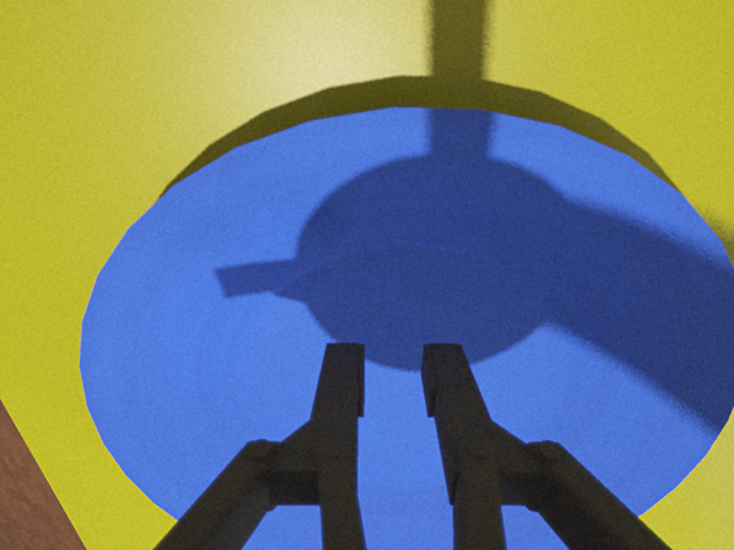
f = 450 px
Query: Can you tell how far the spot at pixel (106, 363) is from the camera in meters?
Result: About 0.146 meters.
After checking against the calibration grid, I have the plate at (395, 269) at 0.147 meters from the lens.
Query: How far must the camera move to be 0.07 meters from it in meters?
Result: 0.077 meters.
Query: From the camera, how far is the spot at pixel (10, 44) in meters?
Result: About 0.117 meters.
